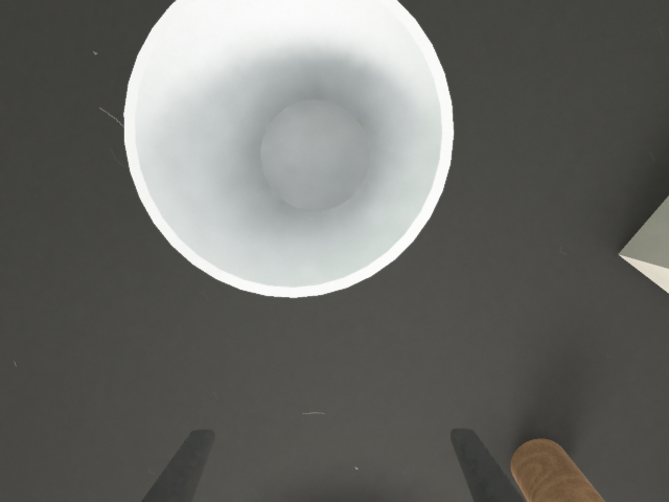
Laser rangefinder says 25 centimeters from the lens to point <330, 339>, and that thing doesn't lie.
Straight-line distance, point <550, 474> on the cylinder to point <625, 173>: 17 centimeters.
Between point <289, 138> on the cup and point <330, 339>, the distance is 11 centimeters.
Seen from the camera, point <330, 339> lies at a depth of 25 centimeters.
